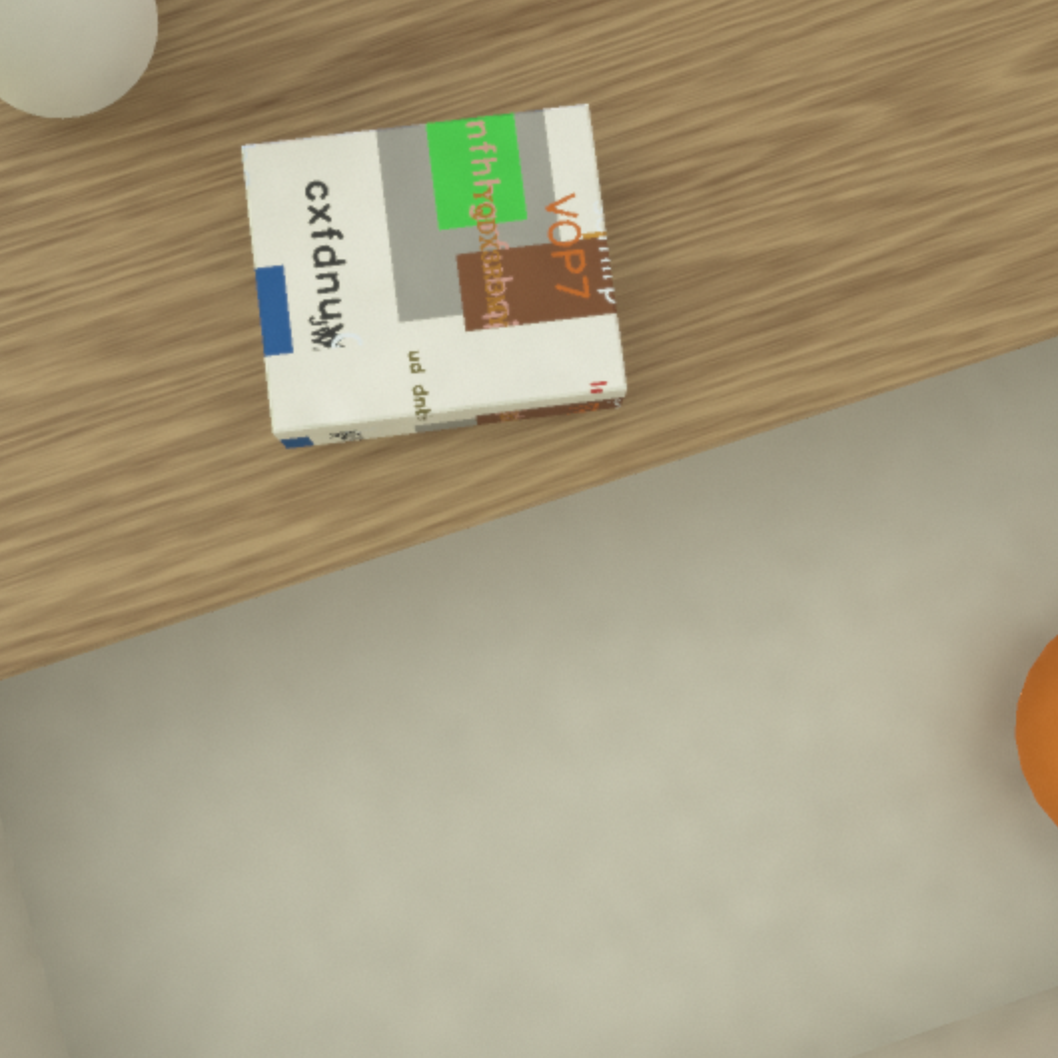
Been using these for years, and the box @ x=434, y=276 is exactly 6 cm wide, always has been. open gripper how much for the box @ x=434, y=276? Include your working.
Physical size = 6.0 cm (given)
So the width is 6.0 cm.
